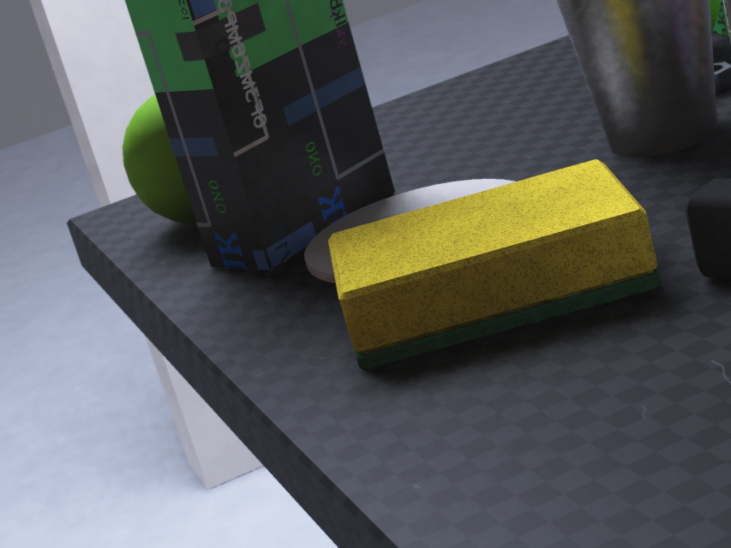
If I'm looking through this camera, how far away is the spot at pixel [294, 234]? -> about 68.1 centimeters
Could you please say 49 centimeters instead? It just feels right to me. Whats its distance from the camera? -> about 68.1 centimeters
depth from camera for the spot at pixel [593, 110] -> about 76.8 centimeters
